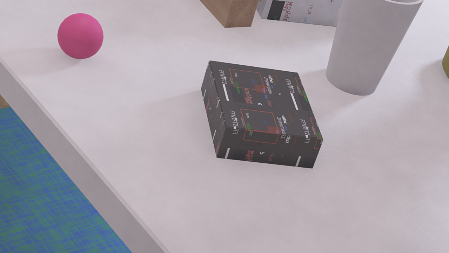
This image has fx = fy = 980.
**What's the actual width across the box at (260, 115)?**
8.7cm

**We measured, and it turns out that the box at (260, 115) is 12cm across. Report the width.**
12cm

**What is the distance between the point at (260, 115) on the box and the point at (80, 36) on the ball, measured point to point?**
21.3cm

